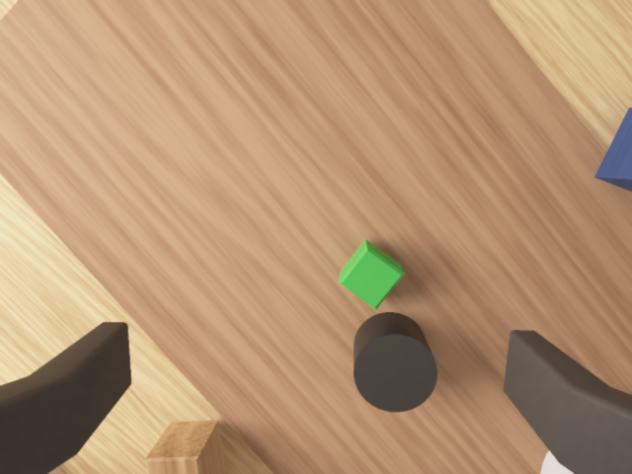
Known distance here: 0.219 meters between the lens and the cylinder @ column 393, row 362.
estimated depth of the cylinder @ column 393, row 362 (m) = 0.219
